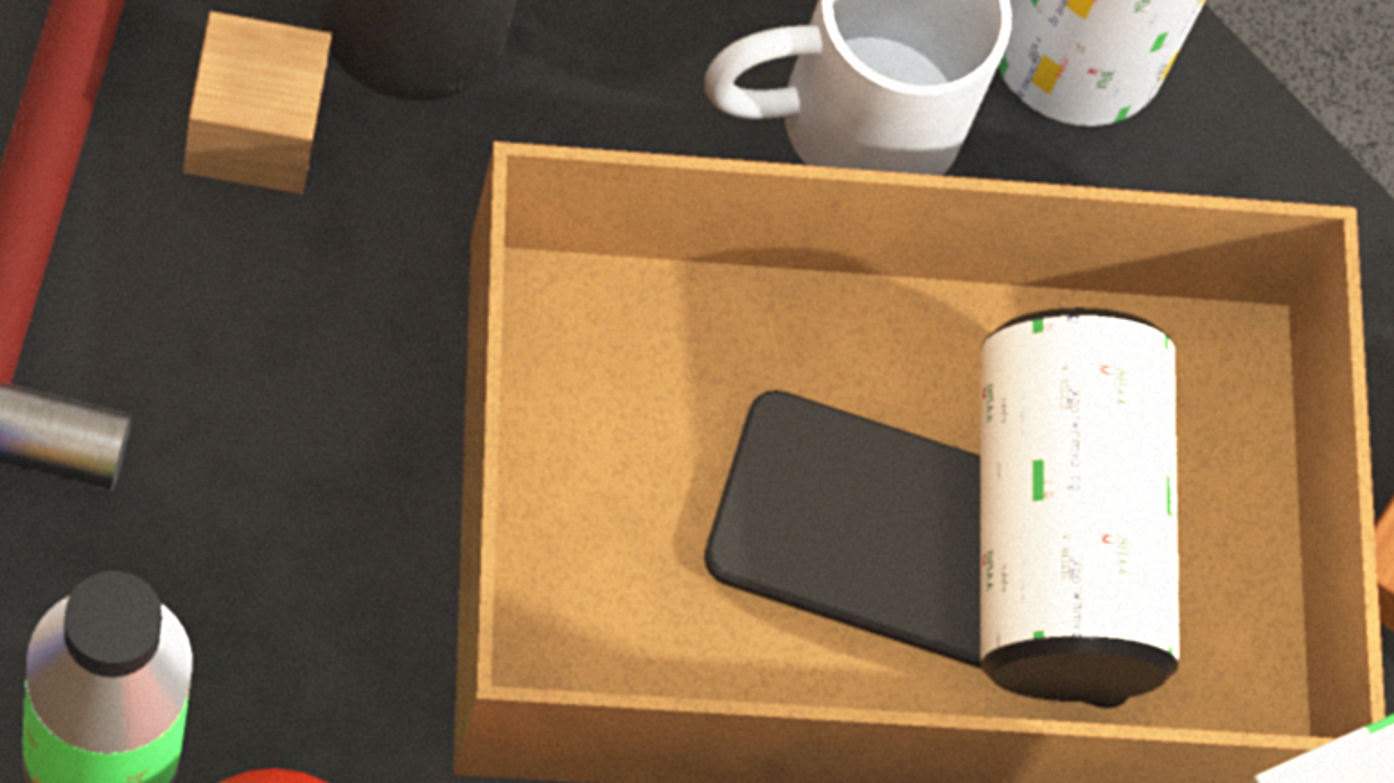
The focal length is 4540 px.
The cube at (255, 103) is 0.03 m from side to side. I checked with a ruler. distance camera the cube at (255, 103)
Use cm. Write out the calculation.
True size = 3.0 cm, as given
Endpoints: (194, 91), (316, 113)
Size in pixels = √((316 - 194)² + (113 - 91)²) = 124 px
Depth = focal length × true size / size in pixels = 4540 × 3.0 / 124 = 109.8 cm
